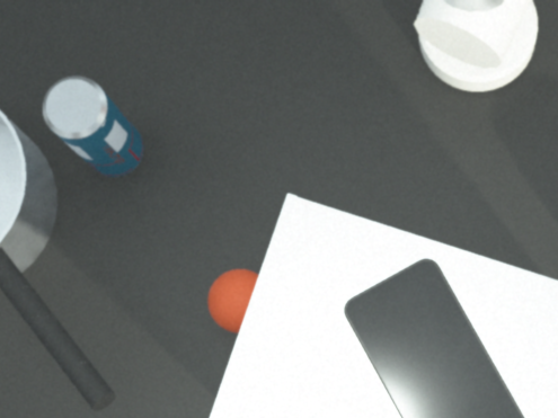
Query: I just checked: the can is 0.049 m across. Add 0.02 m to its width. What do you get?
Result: 0.069 m.
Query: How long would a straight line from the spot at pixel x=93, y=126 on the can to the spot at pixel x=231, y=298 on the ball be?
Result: Around 0.176 m.
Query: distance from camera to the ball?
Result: Around 1.063 m.
